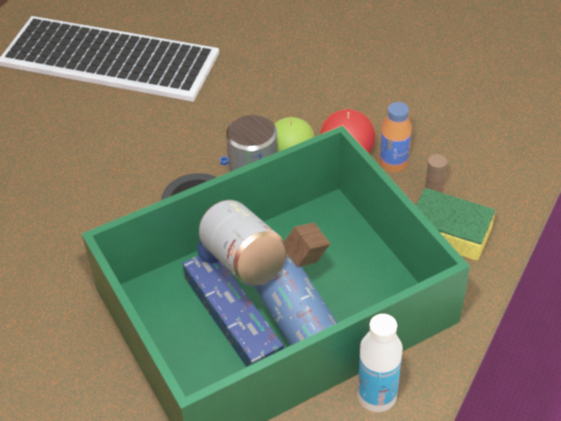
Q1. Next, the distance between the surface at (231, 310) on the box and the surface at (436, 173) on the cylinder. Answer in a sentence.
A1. A string stretched from the surface at (231, 310) on the box to the surface at (436, 173) on the cylinder would measure 0.37 m.

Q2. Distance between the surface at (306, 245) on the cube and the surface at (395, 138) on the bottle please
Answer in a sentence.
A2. The straight-line distance between the surface at (306, 245) on the cube and the surface at (395, 138) on the bottle is 0.29 m.

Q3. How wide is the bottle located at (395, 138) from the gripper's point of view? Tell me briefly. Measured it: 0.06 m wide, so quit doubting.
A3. Edge to edge, the bottle located at (395, 138) spans 0.06 m.

